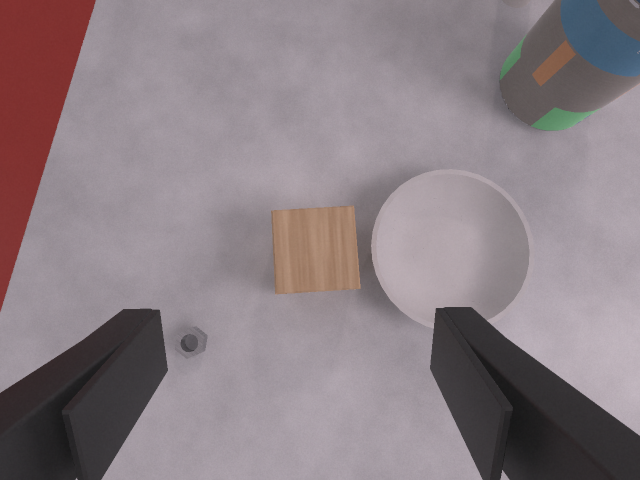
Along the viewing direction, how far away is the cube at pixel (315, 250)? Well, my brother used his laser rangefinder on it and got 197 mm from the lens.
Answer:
197 mm.
